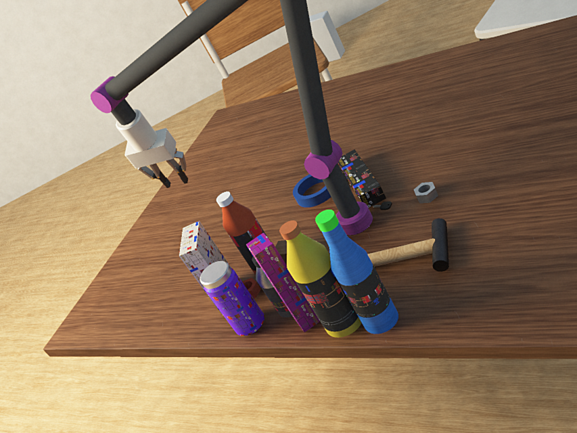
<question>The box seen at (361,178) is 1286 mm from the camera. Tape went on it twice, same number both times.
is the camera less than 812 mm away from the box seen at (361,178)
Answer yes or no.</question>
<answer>no</answer>
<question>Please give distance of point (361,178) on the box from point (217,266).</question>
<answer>Straight line: 370 mm.</answer>
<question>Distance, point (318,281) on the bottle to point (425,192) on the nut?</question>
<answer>It comes to 336 mm.</answer>
